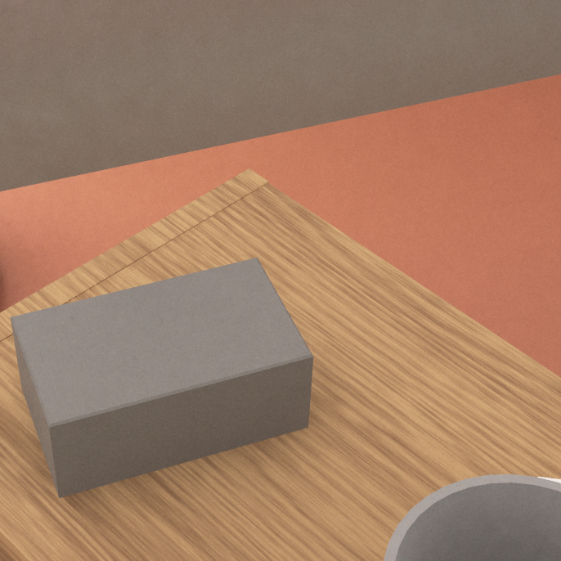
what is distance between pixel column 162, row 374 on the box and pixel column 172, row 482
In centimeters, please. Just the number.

4.3

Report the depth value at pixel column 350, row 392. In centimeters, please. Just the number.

48.9

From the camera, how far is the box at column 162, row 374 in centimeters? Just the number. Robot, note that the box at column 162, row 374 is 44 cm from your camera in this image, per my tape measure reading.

44

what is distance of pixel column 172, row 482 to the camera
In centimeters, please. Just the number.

45.6

